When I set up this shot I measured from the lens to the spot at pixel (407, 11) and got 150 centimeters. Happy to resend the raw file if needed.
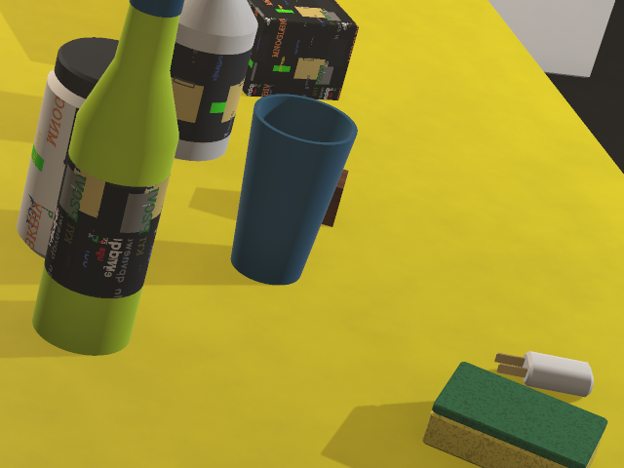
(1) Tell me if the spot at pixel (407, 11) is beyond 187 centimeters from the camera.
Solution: no
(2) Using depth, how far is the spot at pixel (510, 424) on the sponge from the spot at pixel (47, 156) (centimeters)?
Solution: Straight line: 26 centimeters.
